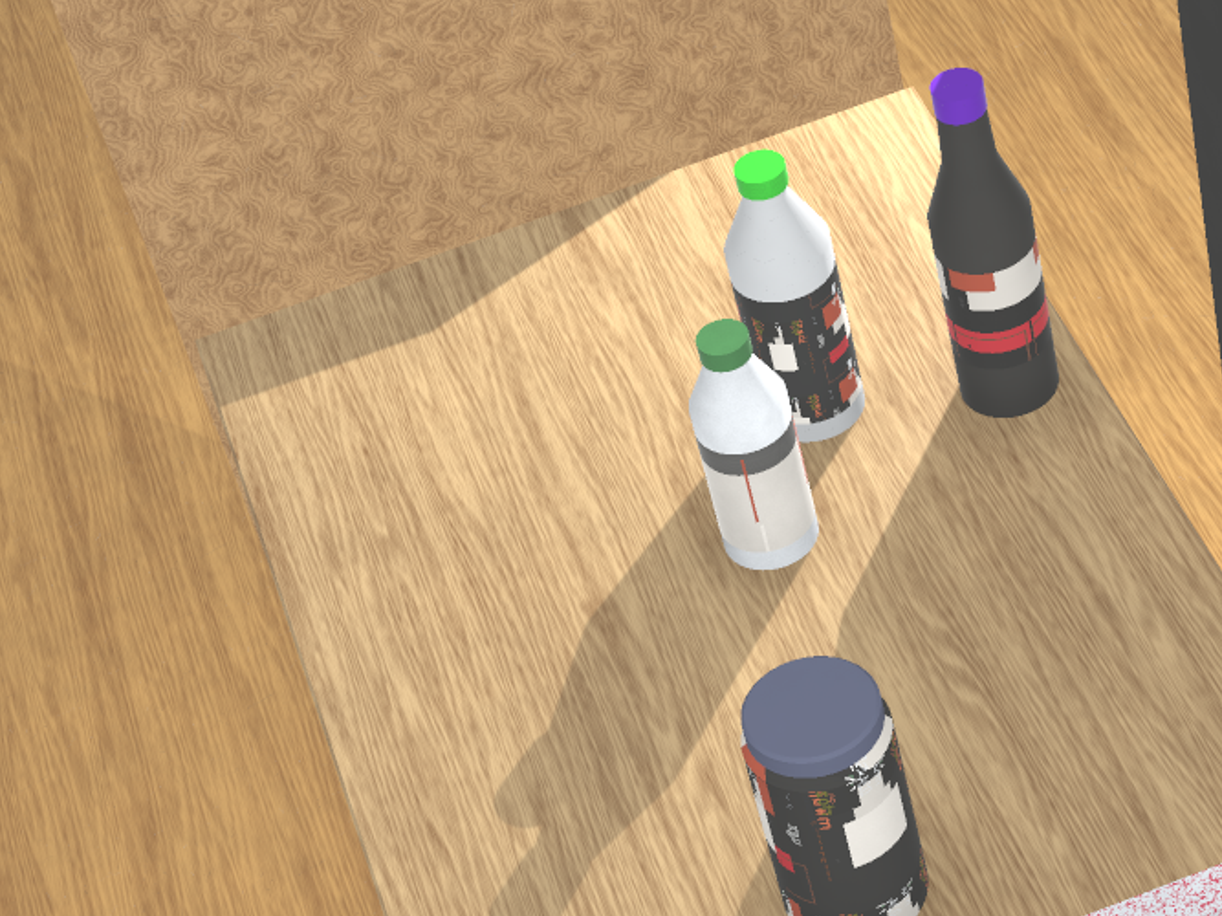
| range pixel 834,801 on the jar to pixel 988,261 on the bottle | 0.4 m |
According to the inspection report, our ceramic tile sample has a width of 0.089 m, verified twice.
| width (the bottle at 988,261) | 0.06 m |
